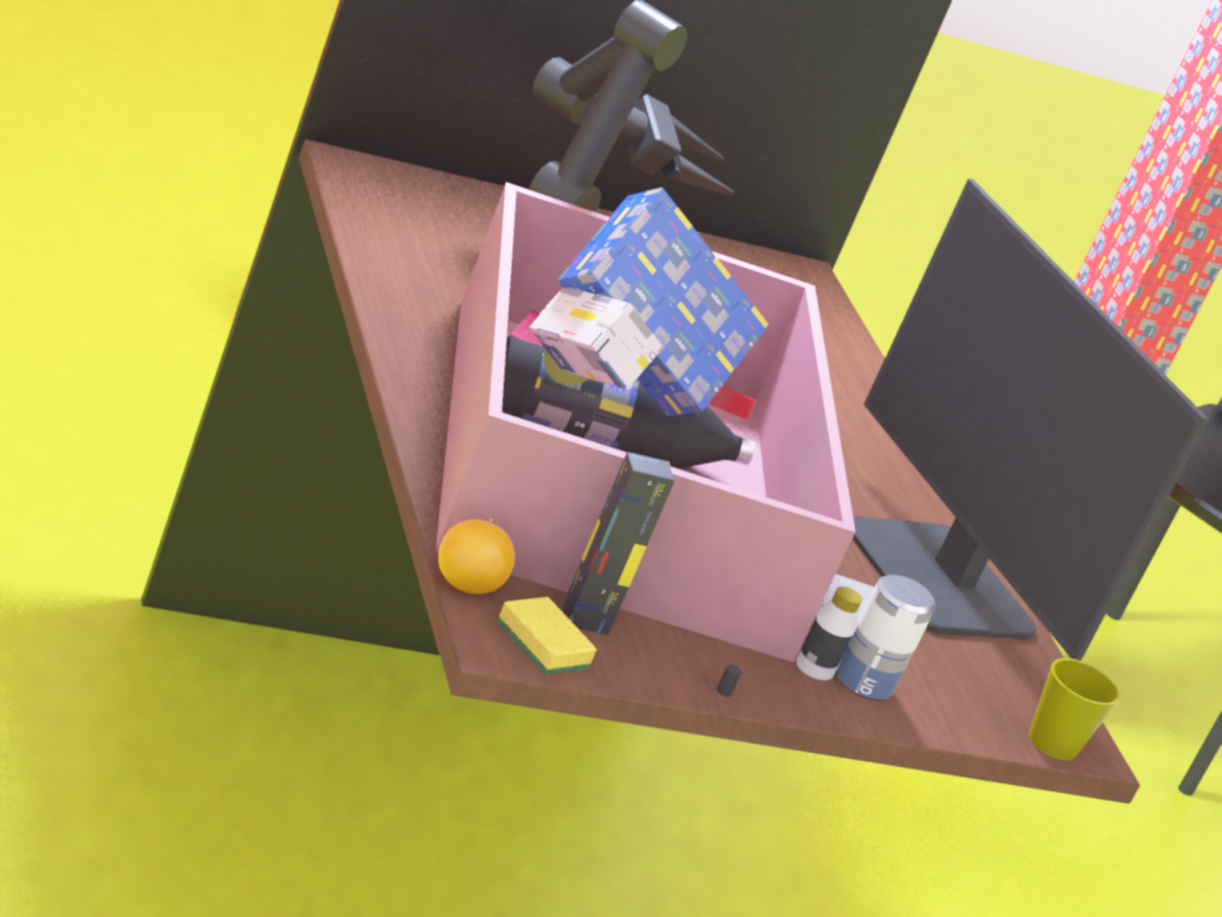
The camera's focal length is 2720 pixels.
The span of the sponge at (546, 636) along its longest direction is 0.1 metres.
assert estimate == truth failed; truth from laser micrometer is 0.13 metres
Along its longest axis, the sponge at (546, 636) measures 0.13 metres.
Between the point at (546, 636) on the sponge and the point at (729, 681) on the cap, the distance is 0.27 metres.
